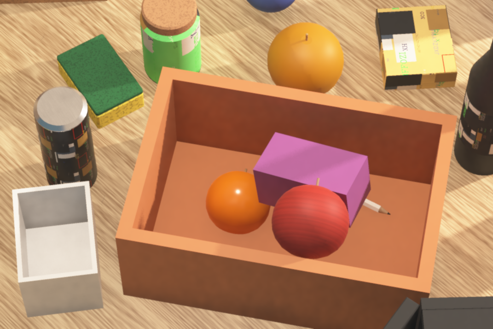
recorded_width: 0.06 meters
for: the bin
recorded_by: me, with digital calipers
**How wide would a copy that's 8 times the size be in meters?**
0.48 meters

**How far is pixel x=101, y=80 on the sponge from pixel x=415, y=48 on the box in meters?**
0.26 meters

